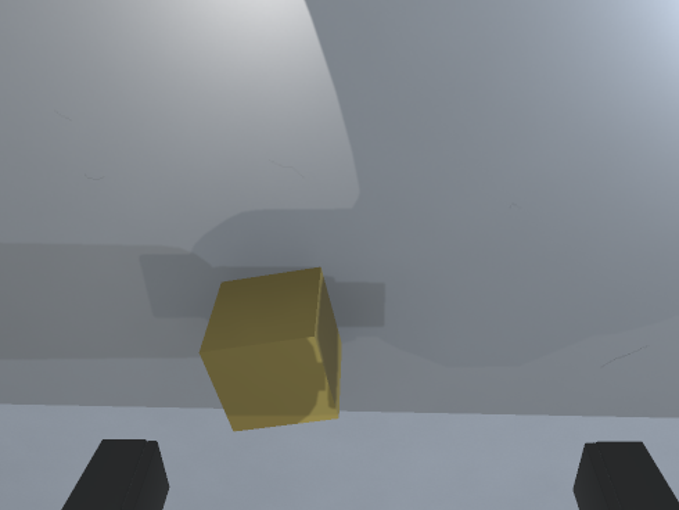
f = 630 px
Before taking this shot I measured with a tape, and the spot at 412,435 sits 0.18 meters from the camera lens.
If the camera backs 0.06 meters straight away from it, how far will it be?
0.24 meters

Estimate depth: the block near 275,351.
0.129 meters

